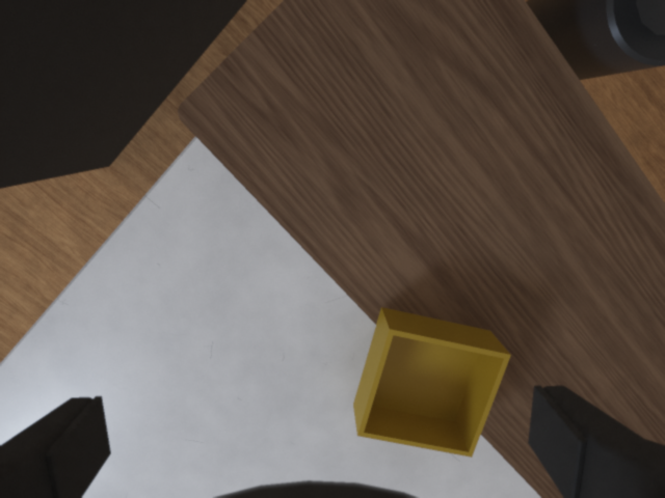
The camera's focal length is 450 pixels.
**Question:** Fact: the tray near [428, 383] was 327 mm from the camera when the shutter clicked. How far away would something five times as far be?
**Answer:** It works out to 1635 mm.

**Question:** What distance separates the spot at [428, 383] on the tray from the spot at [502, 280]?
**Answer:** Straight line: 90 mm.

